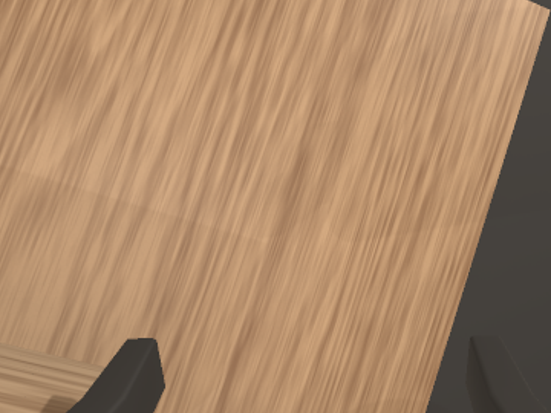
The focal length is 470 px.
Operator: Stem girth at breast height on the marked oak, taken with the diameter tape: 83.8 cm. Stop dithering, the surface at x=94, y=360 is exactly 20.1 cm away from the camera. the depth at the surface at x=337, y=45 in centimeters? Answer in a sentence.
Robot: The camera is 18.9cm from the surface at x=337, y=45.
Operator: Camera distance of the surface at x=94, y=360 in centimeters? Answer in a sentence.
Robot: That's given as 20.1cm.
